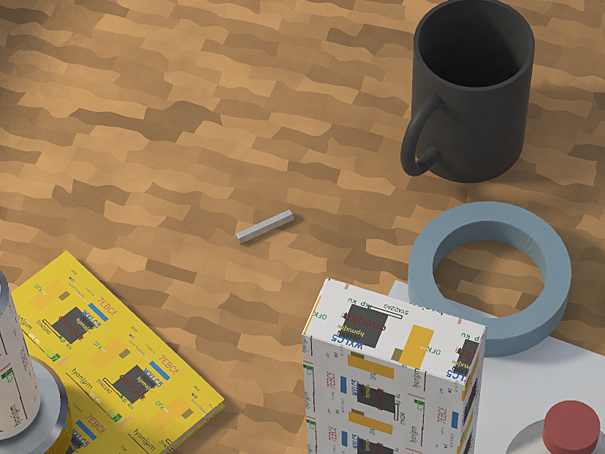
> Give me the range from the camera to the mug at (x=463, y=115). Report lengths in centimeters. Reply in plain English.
Close to 125.8 centimeters.
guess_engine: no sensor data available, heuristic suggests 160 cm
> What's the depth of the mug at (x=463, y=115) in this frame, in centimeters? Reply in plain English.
Roughly 125.8 centimeters.
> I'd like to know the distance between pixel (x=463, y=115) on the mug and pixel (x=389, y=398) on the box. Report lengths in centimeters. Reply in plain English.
They're about 27.1 centimeters apart.
